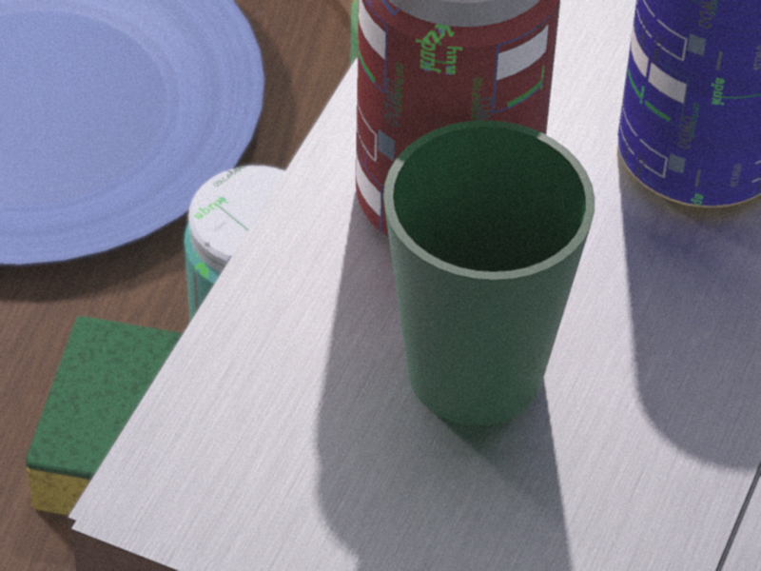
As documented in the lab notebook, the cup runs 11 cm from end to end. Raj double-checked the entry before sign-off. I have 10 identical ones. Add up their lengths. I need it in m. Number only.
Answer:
1.1
